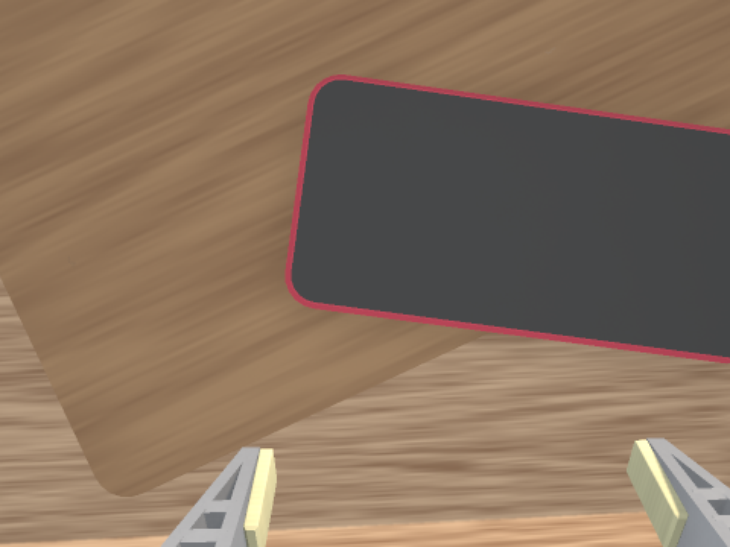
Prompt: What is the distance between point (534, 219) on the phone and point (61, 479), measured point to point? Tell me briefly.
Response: About 162 millimeters, straight-line.

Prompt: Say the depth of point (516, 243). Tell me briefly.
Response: I'd say 168 millimeters.

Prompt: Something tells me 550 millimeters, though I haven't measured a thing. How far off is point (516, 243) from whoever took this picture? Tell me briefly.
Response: Roughly 168 millimeters from the viewpoint.

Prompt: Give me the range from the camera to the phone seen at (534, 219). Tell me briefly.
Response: Its depth is about 168 millimeters.

